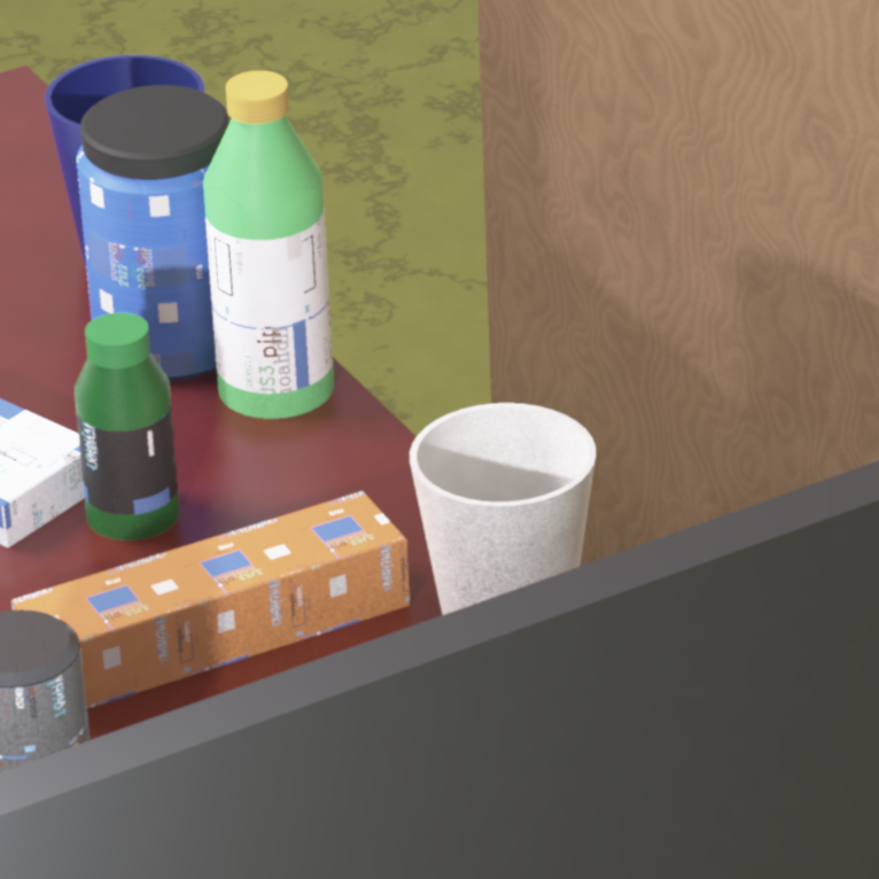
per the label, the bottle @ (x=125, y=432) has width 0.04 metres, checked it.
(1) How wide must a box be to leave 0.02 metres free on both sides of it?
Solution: 0.08 metres
